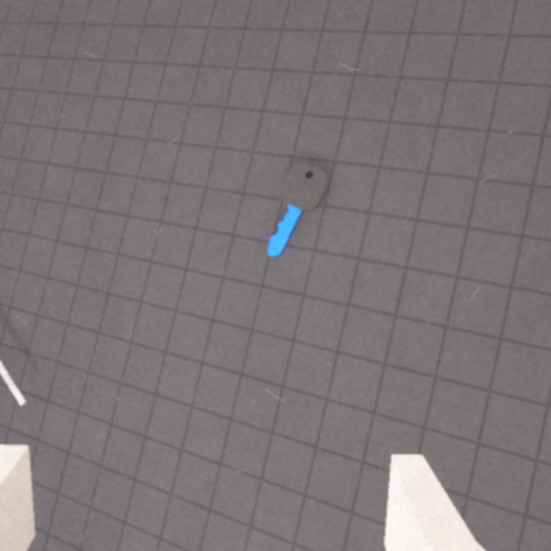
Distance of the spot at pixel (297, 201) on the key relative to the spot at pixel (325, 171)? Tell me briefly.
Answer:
Roughly 2 centimeters in a straight line.
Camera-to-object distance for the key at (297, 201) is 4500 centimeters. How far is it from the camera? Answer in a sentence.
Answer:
Roughly 29.5 centimeters. The 4500 centimeters figure must have the wrong number or unit.
